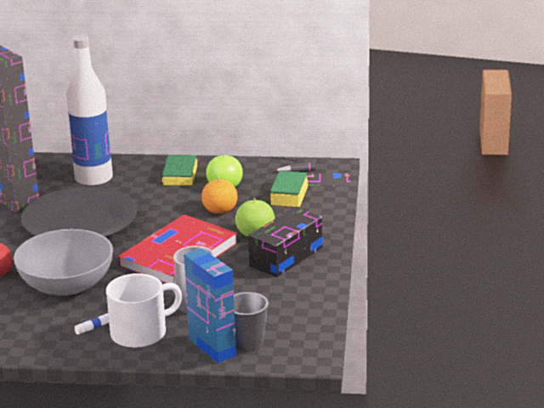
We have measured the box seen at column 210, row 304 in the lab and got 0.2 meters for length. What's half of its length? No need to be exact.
0.1 meters
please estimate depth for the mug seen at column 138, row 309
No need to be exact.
roughly 2.6 meters
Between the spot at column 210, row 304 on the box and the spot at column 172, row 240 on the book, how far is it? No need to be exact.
roughly 0.4 meters
